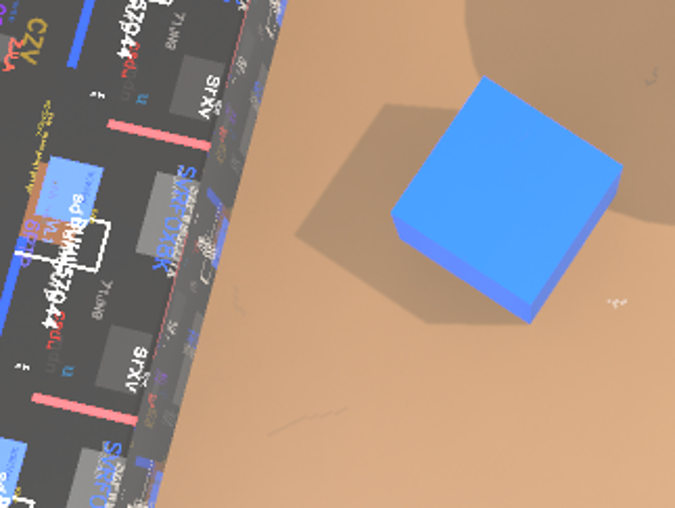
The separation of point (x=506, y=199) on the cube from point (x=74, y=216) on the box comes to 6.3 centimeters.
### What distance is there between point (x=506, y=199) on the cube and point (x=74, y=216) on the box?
It's 6.3 centimeters, as stated.

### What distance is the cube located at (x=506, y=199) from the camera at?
The camera is 30.4 centimeters from the cube located at (x=506, y=199).

